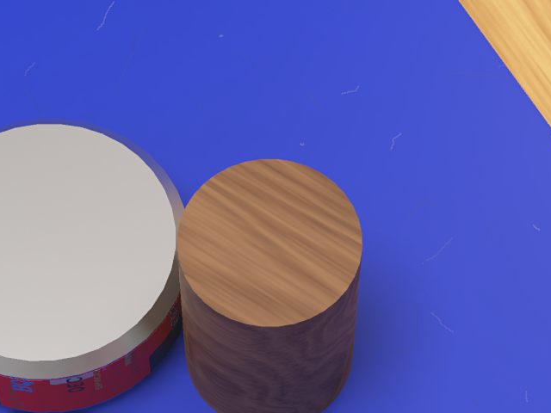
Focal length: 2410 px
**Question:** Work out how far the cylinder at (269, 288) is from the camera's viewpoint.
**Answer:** 65.5 cm

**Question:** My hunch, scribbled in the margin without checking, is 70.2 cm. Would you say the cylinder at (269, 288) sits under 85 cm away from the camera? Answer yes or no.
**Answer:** yes

